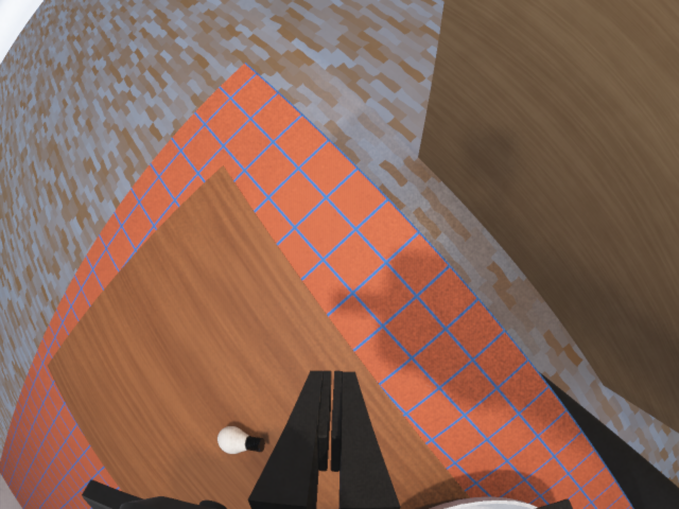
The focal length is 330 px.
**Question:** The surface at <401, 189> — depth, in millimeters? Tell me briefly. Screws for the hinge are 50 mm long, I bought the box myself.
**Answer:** Around 1137 mm.

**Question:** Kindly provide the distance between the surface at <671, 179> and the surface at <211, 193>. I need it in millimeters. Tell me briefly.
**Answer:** Approximately 488 mm.

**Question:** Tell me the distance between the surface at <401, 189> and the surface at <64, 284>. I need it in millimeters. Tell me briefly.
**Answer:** Around 1858 mm, point to point.

